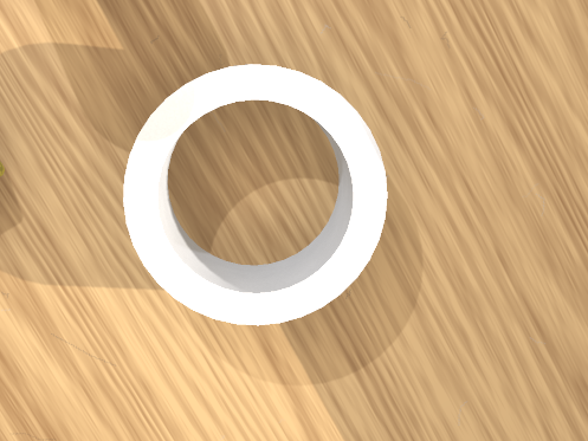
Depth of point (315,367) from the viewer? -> Close to 40.1 cm.
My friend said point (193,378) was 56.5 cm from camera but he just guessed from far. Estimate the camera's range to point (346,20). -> 37.4 cm.
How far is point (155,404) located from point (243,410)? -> I'd say 4.1 cm.
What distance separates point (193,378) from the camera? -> Around 39.8 cm.
